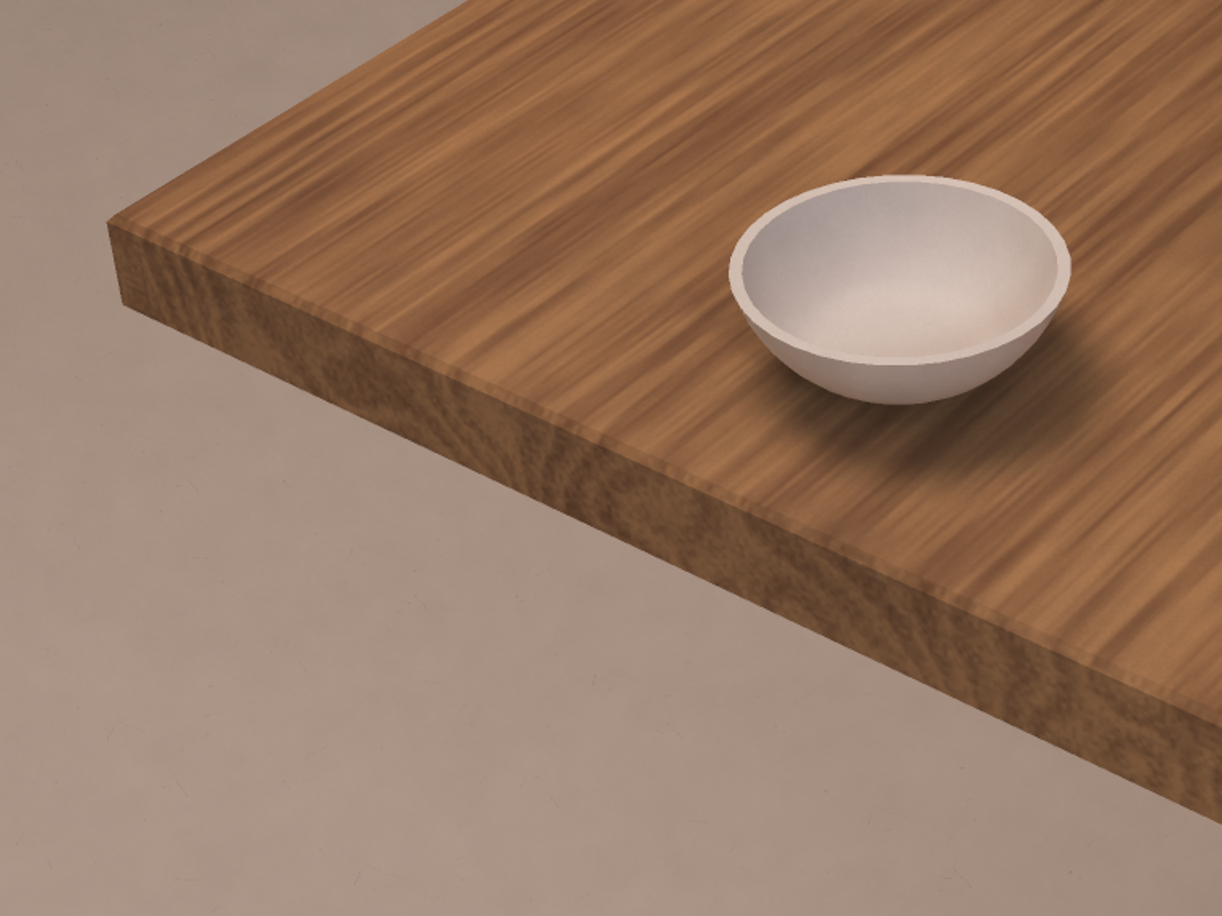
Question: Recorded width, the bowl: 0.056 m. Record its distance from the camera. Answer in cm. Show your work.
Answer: True size = 5.6 cm (your figure)
Opposite edges: (732, 289), (1065, 289)
Size in pixels = 1065 - 732 = 333 px
Focal length ~ 3120 px
Depth = focal length * true size / size in pixels = 3120 * 5.6 / 333 = 52.5 cm
